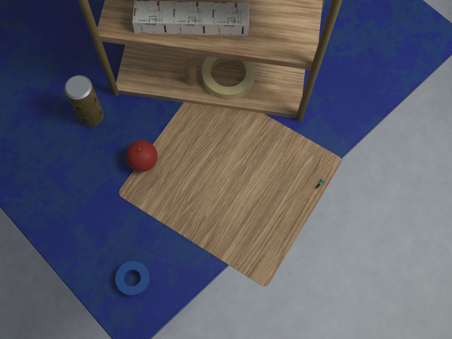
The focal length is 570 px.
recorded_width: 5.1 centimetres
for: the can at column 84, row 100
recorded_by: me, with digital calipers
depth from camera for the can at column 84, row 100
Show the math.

Real size ≈ 5.1 cm (your figure)
Opposite edges: (72, 106), (96, 95)
Size in pixels = √((96 - 72)² + (106 - 95)²) = 26 px
Distance = focal length × real size / size in pixels = 570 × 5.1 / 26 = 111.8 cm
